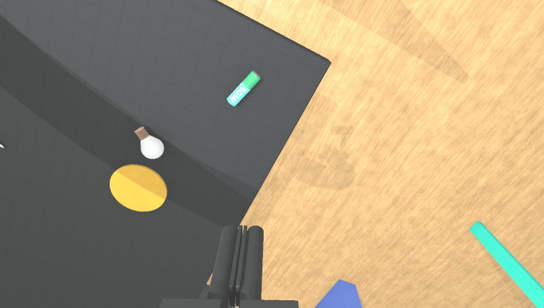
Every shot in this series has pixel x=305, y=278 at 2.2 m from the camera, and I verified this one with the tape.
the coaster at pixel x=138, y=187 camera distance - 0.534 m.
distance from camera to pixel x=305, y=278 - 2.2 m.
